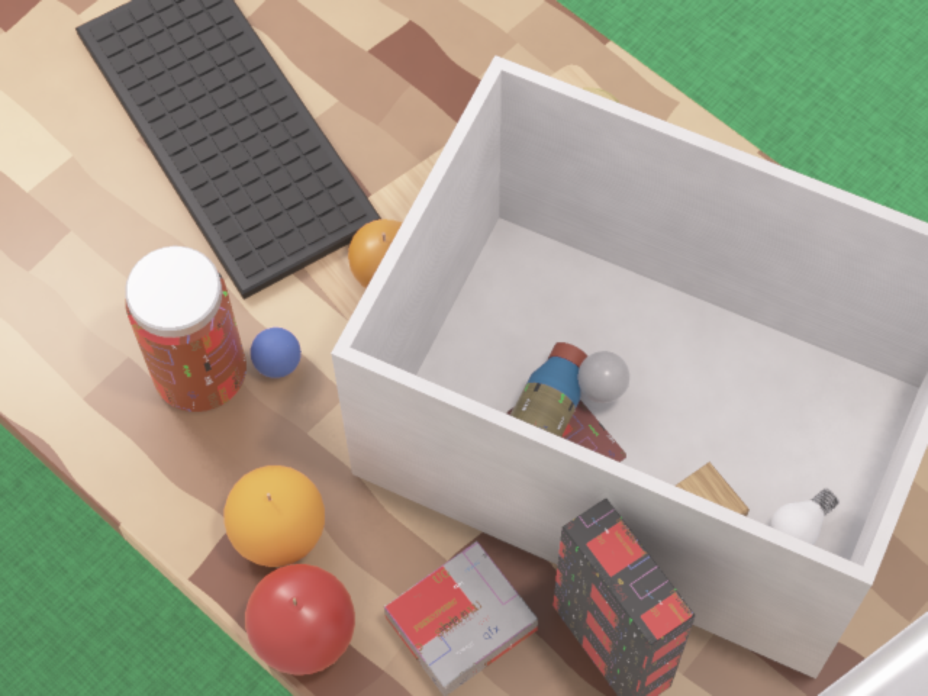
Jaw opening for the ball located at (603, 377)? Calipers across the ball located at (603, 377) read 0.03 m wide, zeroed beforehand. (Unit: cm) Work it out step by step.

True size = 3.0 cm (from the question)
Answer: 3.0 cm
